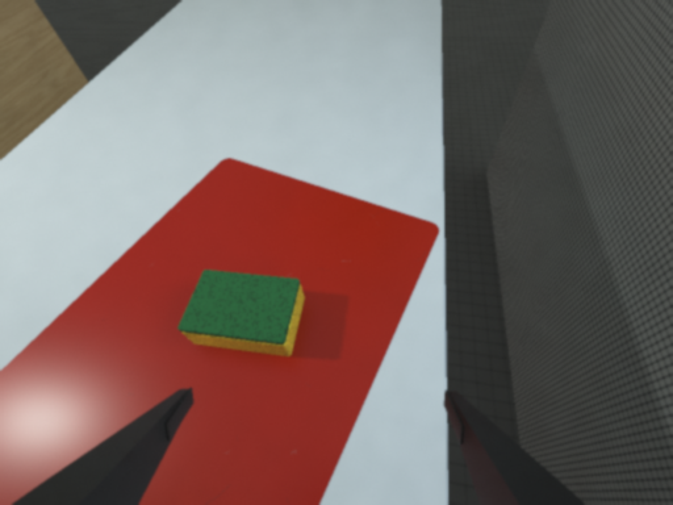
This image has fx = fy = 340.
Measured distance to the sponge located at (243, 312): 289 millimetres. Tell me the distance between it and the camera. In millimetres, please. 289 millimetres.
